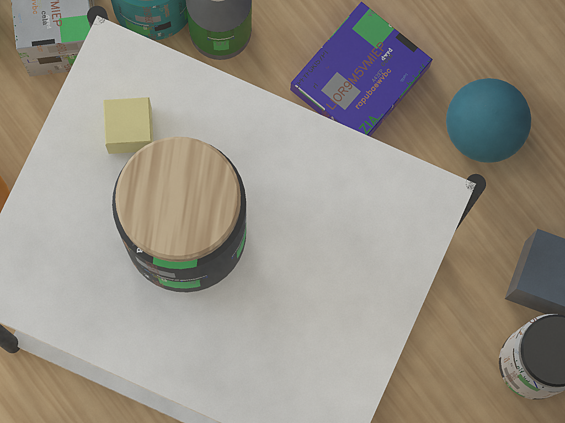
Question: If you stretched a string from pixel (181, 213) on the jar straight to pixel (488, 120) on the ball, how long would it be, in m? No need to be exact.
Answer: 0.46 m

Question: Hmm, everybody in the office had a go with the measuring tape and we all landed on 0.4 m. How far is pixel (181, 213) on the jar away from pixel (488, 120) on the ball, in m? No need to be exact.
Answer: 0.4 m

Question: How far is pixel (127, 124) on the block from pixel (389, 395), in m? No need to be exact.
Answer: 0.36 m

